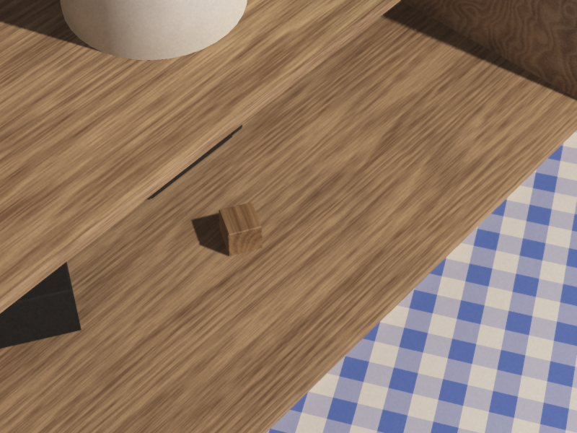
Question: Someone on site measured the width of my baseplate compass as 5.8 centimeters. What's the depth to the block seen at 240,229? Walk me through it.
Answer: True size ≈ 2.0 cm
Endpoints: (221, 233), (260, 223)
Size in the image = √((260 − 221)² + (233 − 223)²) = 40 px
Focal length ≈ 1200 px
Depth = focal length × true size / size in the image = 1200 × 2.0 / 40 = 60.0 cm
